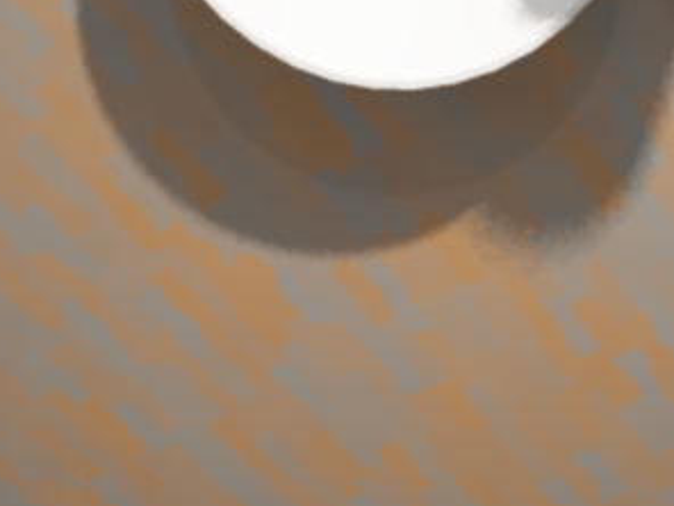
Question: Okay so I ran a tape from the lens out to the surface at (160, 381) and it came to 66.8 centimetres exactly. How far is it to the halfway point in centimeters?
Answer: Going by the figure you gave, it's 33.4 centimetres.

